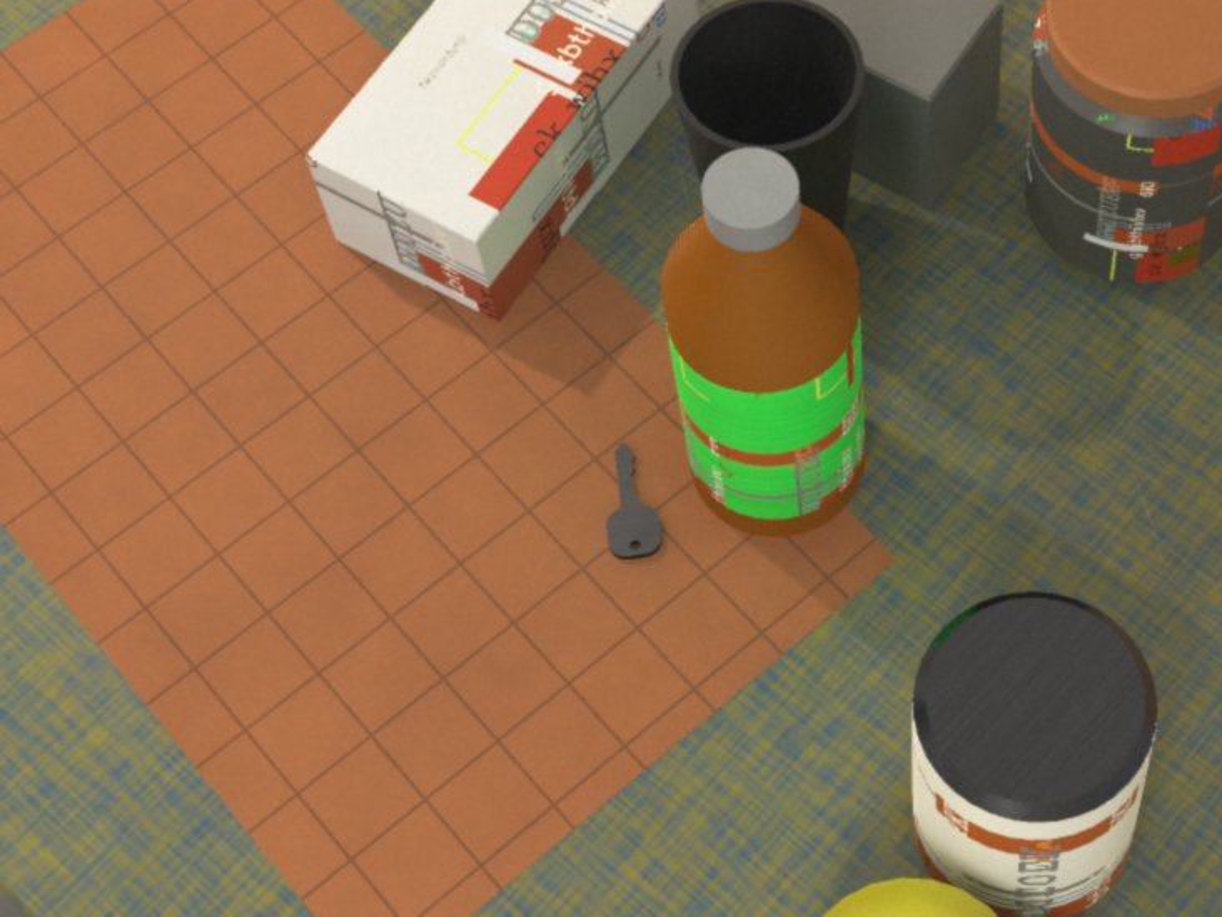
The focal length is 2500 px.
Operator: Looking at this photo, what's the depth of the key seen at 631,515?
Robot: 35.7 in.
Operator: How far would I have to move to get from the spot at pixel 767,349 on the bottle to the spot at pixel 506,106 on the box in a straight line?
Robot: About 7.6 in, straight-line.
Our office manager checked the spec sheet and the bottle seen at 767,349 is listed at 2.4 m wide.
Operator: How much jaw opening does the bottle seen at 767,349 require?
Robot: About 2.4 in, going by the photo. Is 2.4 m a typo?
